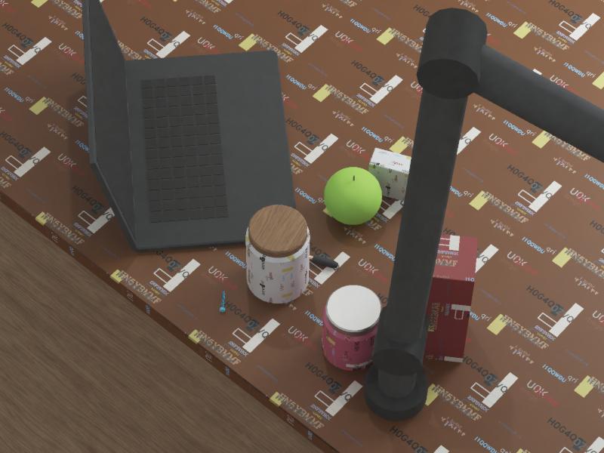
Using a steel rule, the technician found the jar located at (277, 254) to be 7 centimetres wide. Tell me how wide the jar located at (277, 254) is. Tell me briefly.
7 centimetres, going by the figure you gave.

